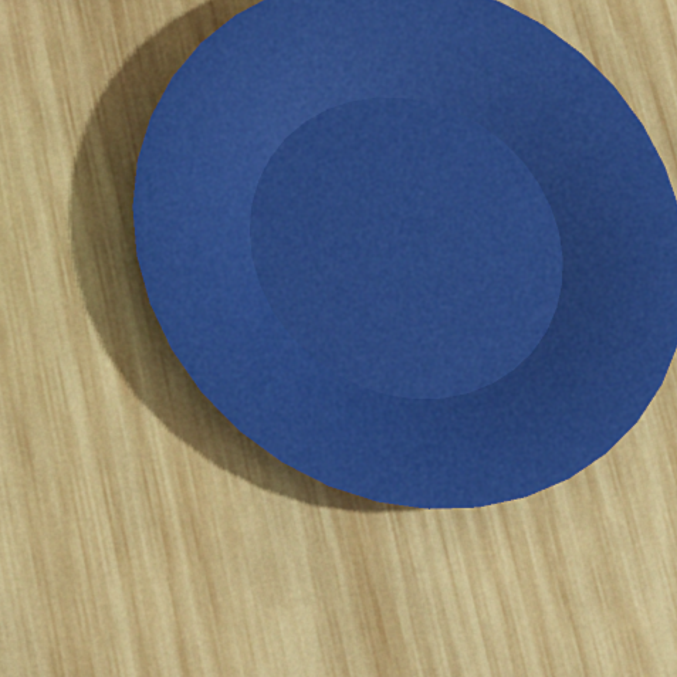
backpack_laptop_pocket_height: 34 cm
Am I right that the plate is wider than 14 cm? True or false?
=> true
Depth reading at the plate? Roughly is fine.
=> 97 cm
